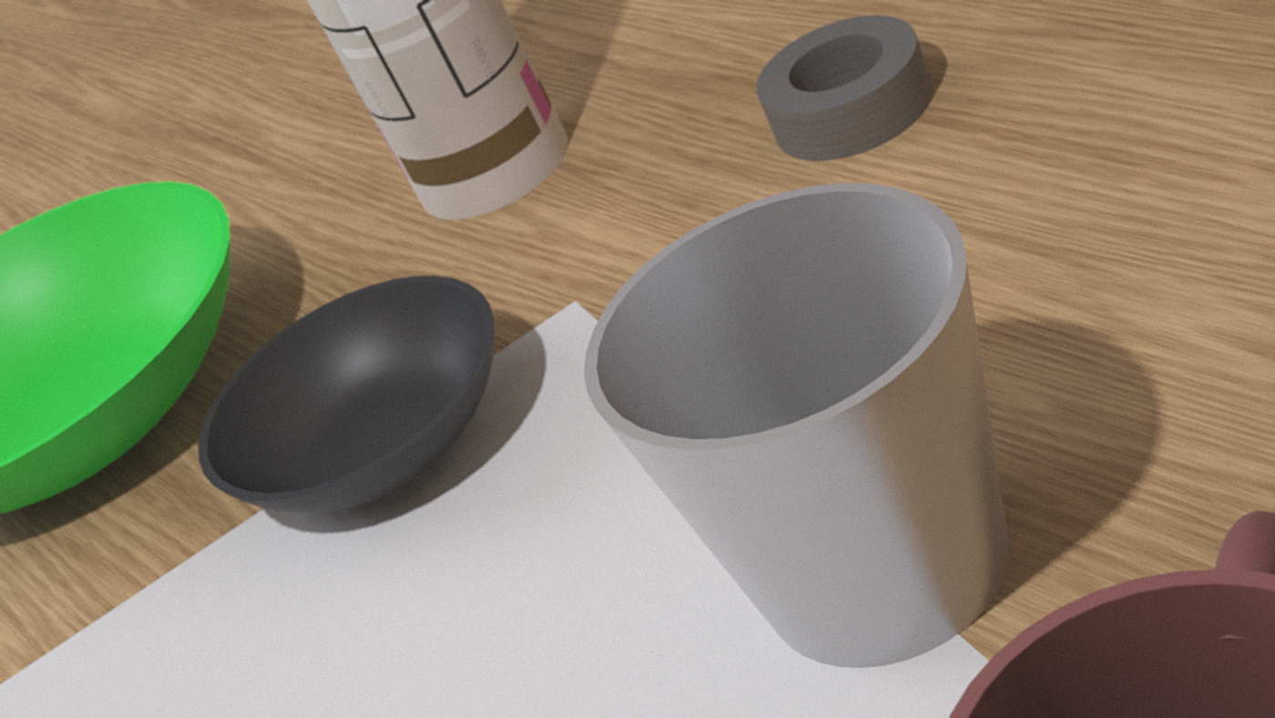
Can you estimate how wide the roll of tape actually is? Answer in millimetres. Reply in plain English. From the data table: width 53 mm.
53 mm wide.
